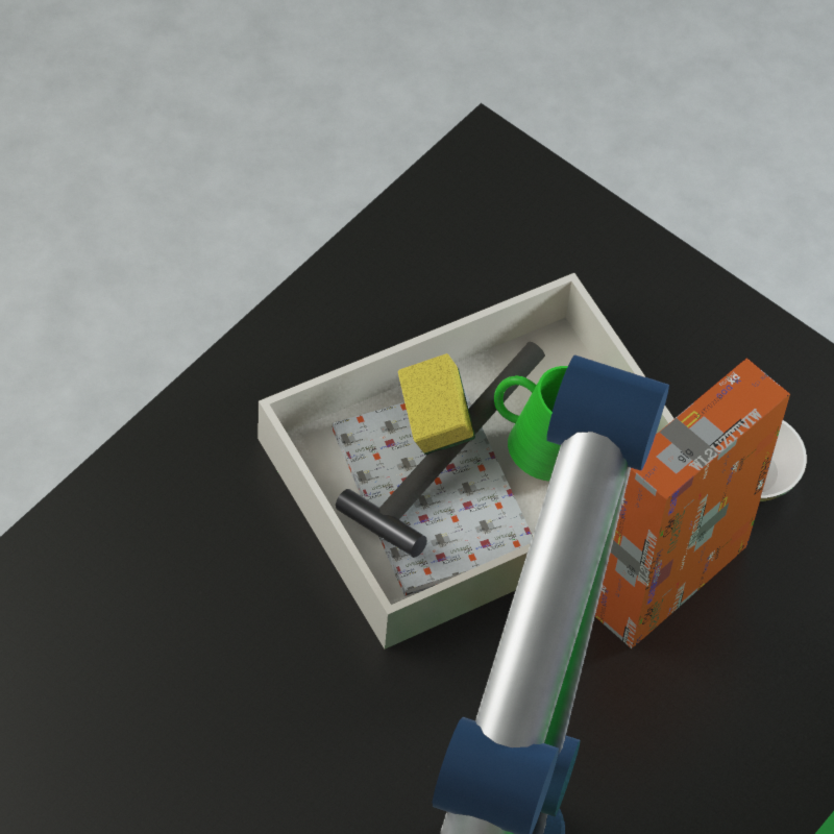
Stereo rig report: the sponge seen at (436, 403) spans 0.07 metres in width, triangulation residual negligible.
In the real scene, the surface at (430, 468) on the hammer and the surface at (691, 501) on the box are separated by 0.37 metres, point to point.
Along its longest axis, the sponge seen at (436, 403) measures 0.1 metres.
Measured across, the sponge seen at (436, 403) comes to 0.07 metres.
